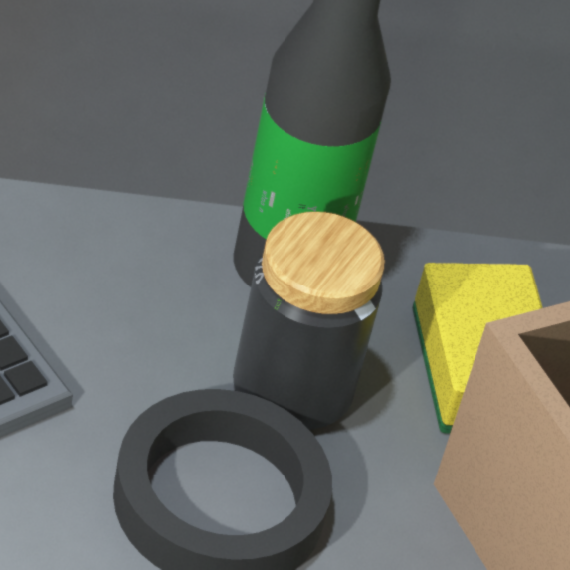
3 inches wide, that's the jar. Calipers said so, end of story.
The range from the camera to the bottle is 52.3 inches.
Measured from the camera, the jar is 51.2 inches away.
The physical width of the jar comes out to 3 inches.
